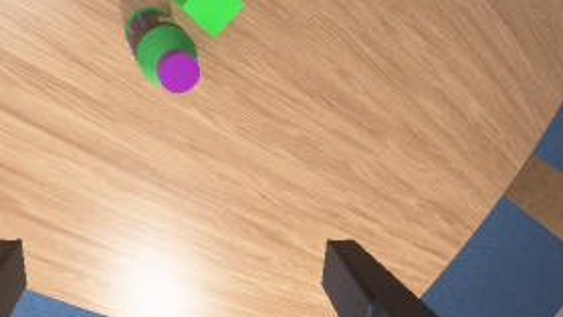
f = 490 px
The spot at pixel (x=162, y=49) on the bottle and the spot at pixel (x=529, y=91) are 63cm apart.
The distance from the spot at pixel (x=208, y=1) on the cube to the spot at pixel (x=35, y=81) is 18cm.
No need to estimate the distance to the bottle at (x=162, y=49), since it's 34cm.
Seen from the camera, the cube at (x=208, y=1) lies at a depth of 40cm.
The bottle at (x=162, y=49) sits 34cm from the camera.
